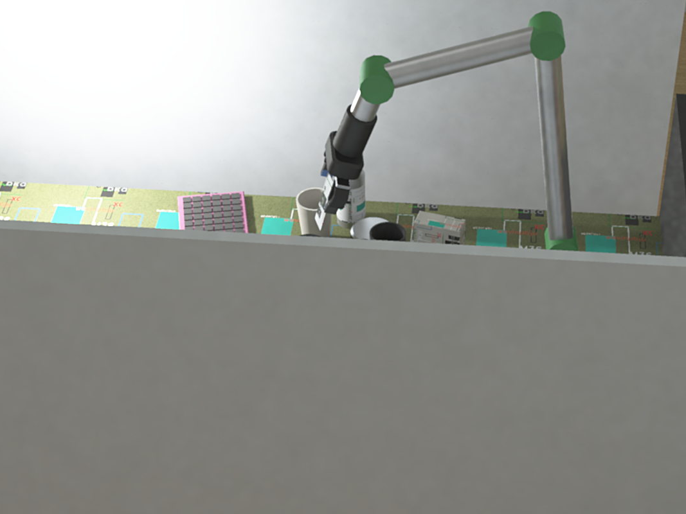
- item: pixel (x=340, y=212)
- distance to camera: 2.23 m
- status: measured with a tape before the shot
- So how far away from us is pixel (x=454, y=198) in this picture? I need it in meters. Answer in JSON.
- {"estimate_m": 2.46}
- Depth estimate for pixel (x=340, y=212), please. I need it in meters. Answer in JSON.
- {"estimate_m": 2.23}
